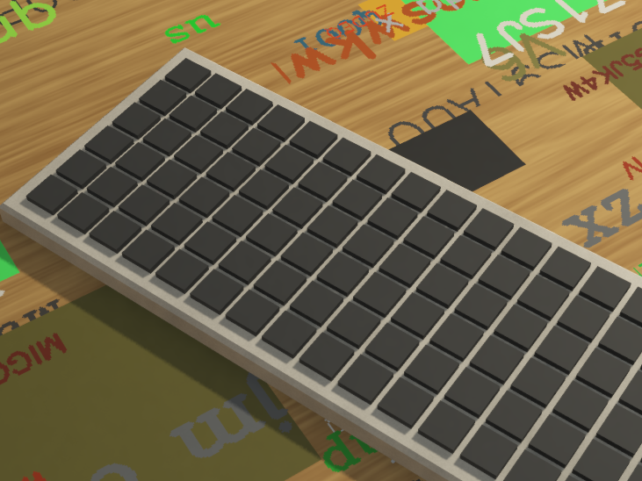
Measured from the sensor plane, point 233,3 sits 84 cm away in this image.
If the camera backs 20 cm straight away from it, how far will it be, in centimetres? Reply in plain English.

That would be 104 cm.

